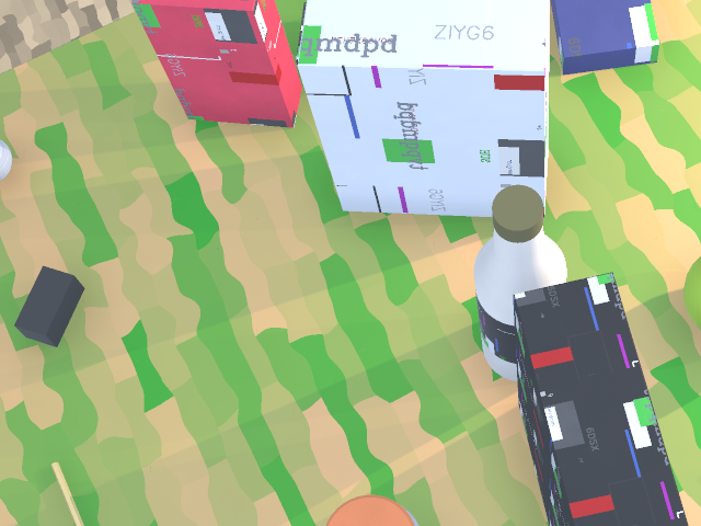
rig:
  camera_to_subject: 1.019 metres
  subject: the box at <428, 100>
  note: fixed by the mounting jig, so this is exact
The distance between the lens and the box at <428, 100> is 1.019 metres.
